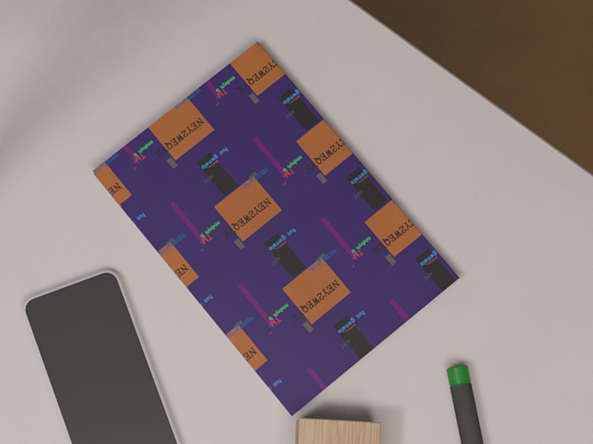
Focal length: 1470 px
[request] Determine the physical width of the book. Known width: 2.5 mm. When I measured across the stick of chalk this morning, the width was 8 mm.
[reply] That 2.5 mm doesn't fit this picture. I'd estimate 154 mm.
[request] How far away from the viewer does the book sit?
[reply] Approximately 1049 mm
